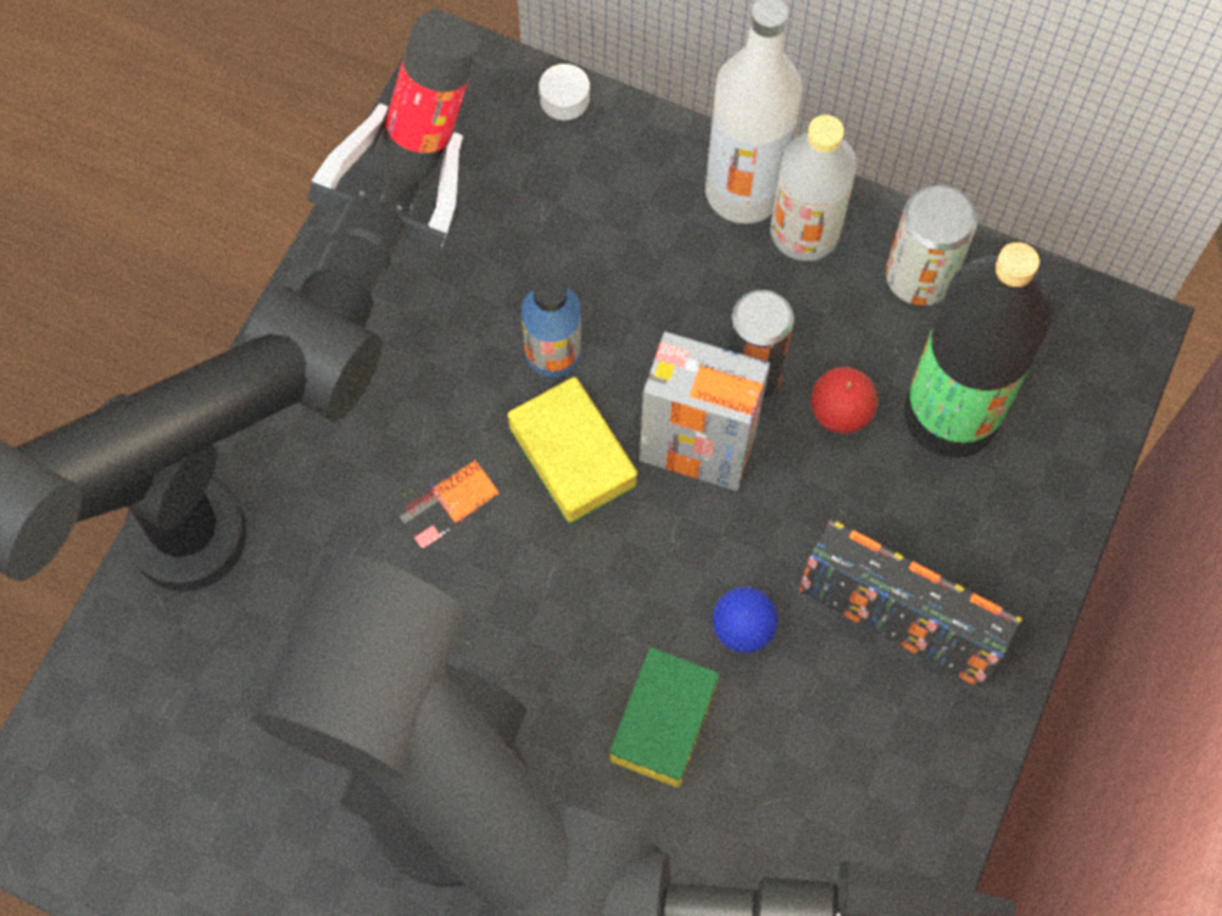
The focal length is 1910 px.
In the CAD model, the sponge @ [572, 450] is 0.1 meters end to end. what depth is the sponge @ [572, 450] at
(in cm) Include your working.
Actual span ~ 10.0 cm (your figure)
Endpoints: (539, 396), (606, 504)
Span in the image = sqrt((606 - 539)**2 + (504 - 396)**2) = 127 px
Depth = focal length * actual span / span in the image = 1910 * 10.0 / 127 = 150.4 cm
